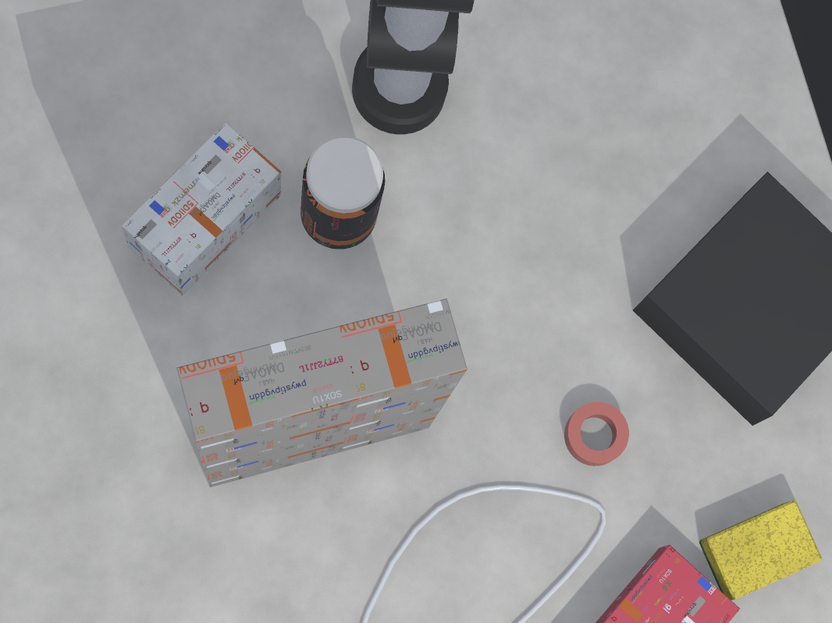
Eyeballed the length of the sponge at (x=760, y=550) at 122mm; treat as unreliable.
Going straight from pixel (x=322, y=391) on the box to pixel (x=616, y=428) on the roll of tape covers 377mm.
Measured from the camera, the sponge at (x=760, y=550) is 1416mm away.
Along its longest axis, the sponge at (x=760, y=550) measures 91mm.
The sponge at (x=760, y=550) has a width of 57mm.
